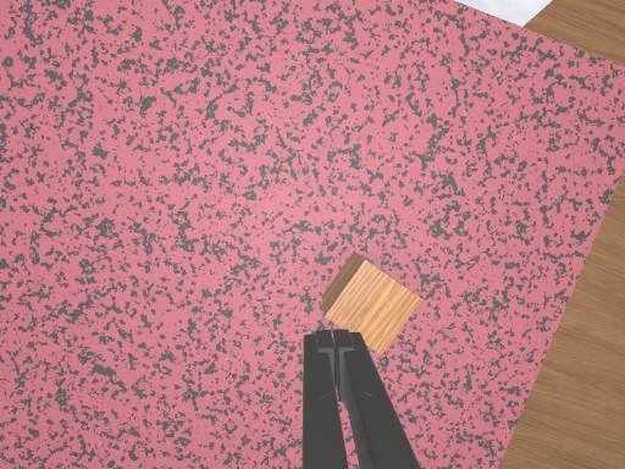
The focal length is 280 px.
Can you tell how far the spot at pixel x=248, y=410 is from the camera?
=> 0.26 m from the camera.
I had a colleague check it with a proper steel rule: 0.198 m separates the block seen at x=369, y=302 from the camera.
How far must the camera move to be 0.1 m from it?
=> That would be 0.098 m.
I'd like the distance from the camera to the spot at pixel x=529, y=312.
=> The depth is 0.25 m.
